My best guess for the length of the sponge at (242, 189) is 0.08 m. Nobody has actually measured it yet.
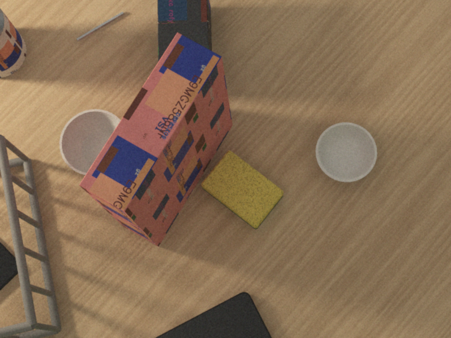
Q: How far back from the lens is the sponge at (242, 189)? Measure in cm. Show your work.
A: Actual size ≈ 9.3 cm
Edge pixels: (214, 167), (270, 211)
Apparent size = √((270 − 214)² + (211 − 167)²) = 71 px
Focal length ≈ 850 px
Distance from the camera = focal length × actual size / apparent size = 850 × 9.3 / 71 = 111.3 cm
